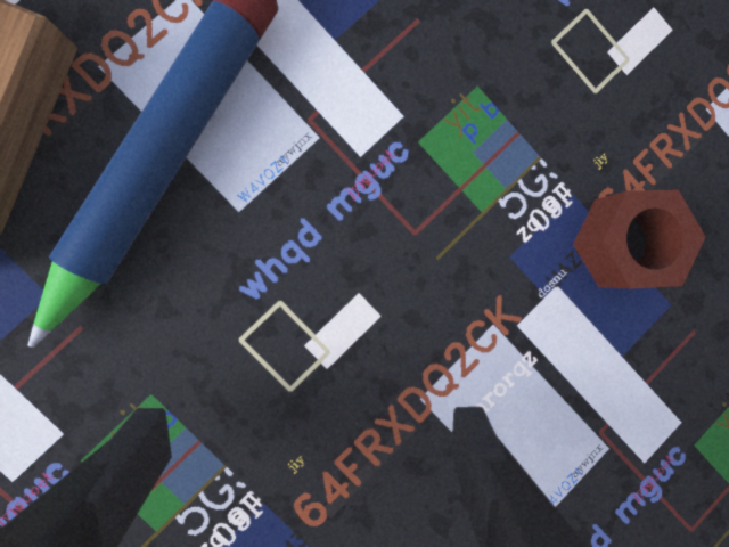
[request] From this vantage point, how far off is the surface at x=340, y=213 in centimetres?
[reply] 15.3 cm
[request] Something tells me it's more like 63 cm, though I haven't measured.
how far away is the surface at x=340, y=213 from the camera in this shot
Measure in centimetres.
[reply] 15.3 cm
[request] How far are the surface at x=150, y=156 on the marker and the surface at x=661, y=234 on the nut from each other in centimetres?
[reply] 17 cm
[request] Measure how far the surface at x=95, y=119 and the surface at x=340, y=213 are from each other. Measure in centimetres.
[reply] 8.4 cm
